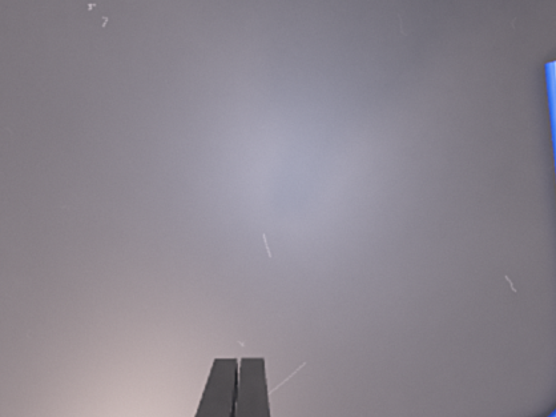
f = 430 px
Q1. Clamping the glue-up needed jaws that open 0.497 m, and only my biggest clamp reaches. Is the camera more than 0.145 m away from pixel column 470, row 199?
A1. yes

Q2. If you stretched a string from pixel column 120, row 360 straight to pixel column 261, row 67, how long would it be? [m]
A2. about 0.14 m

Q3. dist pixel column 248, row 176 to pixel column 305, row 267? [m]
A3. about 0.046 m

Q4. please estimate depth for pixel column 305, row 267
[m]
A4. about 0.186 m

